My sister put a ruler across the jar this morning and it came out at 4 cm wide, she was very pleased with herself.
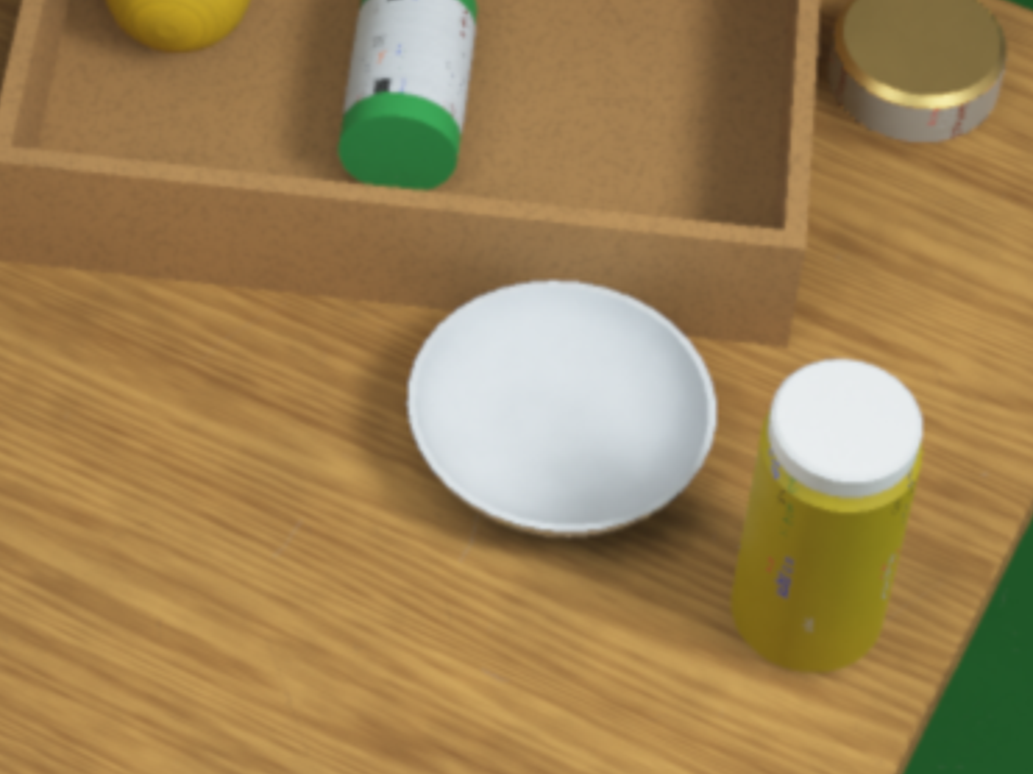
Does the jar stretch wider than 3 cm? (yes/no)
yes

